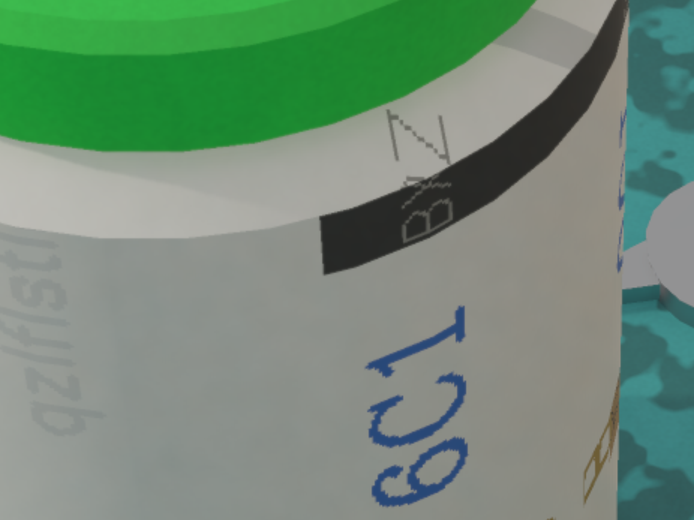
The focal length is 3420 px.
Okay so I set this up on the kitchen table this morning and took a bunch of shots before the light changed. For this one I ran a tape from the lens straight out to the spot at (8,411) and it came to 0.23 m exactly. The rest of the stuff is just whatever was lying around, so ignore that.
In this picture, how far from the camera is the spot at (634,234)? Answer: approximately 0.328 m
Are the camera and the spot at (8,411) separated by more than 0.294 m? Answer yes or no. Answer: no
